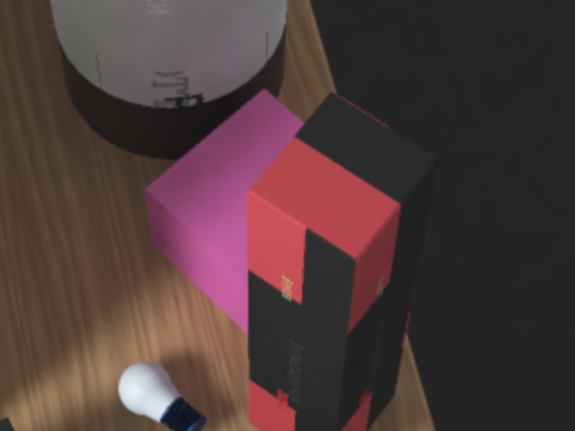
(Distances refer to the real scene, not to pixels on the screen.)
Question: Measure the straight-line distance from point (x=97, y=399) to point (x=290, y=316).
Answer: about 13.6 centimetres

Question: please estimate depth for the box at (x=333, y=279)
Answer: about 50.9 centimetres

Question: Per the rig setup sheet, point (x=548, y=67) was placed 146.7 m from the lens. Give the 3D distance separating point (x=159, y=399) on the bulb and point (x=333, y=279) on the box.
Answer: about 15.7 centimetres

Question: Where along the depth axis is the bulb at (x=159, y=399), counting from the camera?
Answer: about 64.6 centimetres

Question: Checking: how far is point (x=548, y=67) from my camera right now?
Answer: 146.7 m can't be right. It looks like about 146.7 centimetres.

